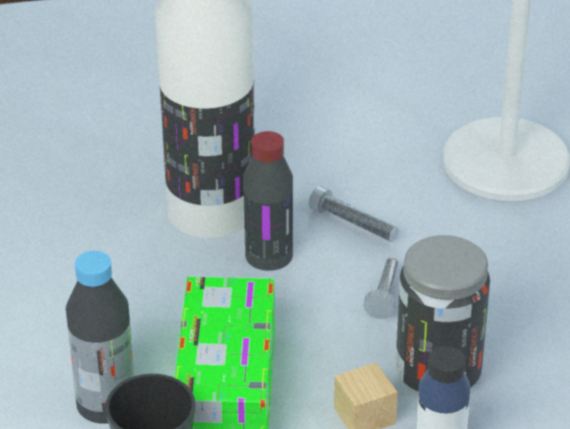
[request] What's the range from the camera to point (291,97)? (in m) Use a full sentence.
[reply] The depth of point (291,97) is 1.9 metres.
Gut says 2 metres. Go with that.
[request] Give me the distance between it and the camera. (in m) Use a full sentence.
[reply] The distance between the lens and point (291,97) is 1.9 metres.
